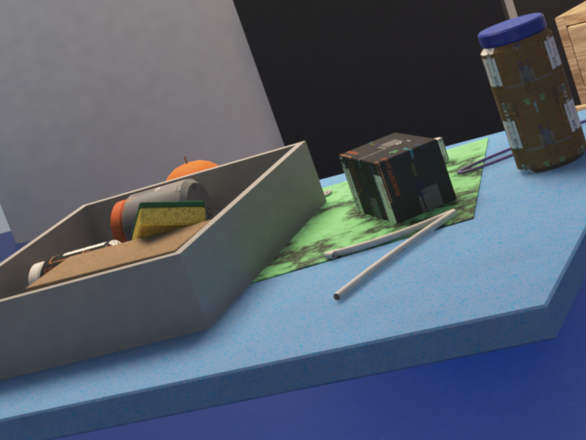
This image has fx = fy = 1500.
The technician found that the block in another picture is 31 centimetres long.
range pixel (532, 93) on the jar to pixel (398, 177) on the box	16 centimetres
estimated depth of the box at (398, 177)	149 centimetres
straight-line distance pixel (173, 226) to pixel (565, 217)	41 centimetres
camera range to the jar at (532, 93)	148 centimetres
